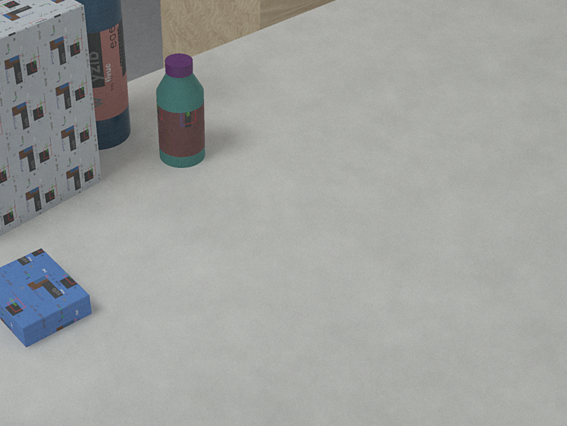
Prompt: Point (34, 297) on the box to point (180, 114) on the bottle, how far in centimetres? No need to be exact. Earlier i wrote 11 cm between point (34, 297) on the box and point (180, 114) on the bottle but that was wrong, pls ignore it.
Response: 27

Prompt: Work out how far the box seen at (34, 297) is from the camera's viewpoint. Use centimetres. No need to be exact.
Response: 94

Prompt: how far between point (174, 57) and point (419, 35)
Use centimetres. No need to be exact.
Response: 45

